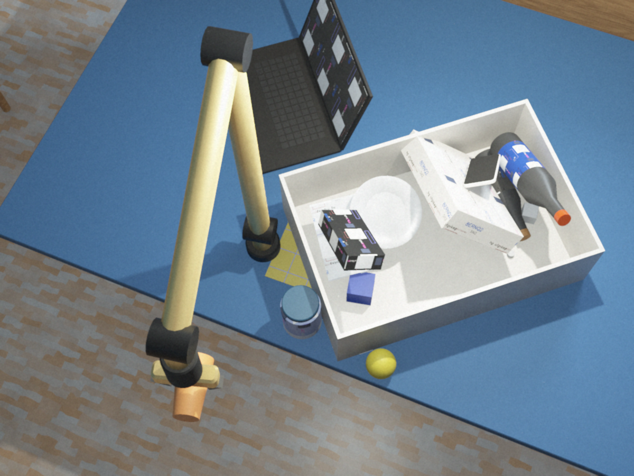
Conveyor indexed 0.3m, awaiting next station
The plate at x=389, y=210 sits 2m from the camera.
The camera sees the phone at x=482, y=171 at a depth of 1.9m.
